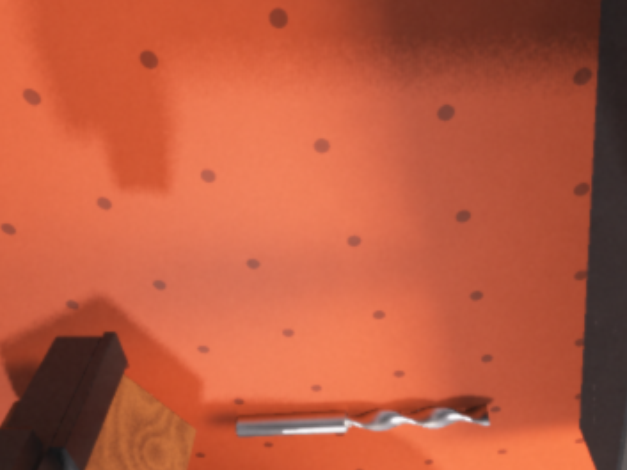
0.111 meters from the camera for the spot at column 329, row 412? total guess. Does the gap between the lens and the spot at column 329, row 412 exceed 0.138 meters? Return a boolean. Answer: True
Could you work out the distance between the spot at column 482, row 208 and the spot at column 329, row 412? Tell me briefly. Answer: I'd say 0.084 meters.
